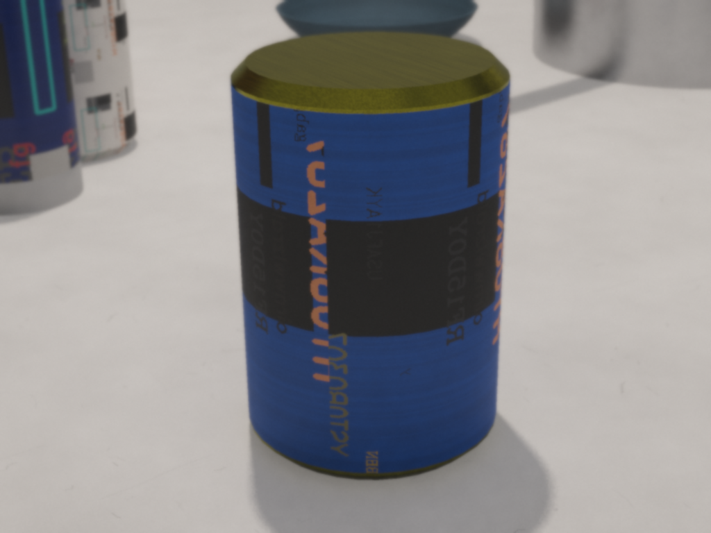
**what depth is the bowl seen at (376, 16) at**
85.7 cm.

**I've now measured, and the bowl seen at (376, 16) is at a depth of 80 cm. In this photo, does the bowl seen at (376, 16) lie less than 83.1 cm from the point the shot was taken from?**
Yep.

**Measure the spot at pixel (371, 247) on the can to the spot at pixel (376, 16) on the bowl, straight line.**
56.3 cm.

